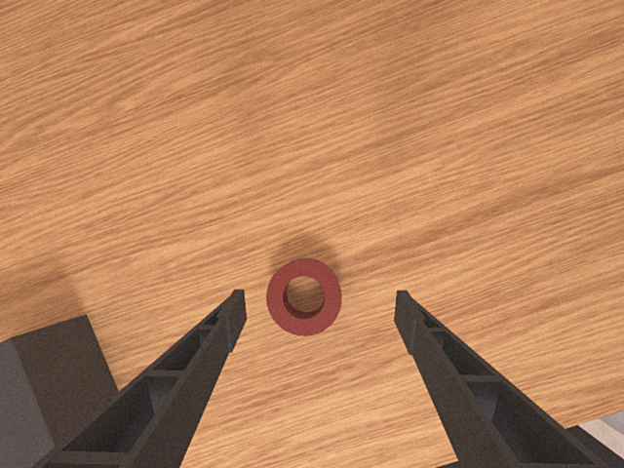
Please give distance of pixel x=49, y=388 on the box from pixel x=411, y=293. approximately 26.9 cm
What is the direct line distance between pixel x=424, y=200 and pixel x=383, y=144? approximately 5.6 cm
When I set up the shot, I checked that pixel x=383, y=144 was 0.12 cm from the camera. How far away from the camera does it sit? Roughly 21 cm. The 0.12 cm figure must have the wrong number or unit.
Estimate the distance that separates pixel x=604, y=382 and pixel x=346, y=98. approximately 29.8 cm
